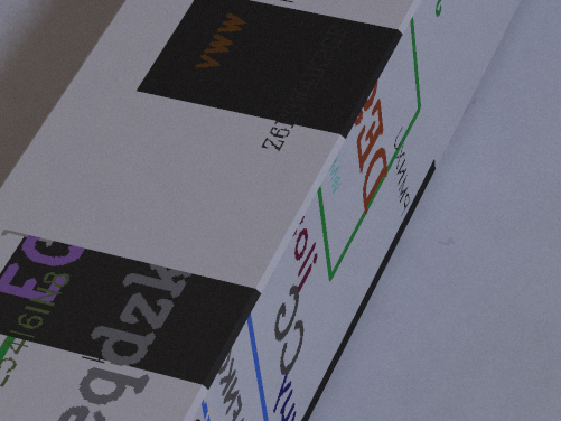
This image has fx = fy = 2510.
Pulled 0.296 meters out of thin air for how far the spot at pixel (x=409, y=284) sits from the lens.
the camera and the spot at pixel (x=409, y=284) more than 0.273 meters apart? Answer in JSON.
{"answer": true}
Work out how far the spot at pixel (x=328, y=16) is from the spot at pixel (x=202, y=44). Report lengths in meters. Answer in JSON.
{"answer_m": 0.021}
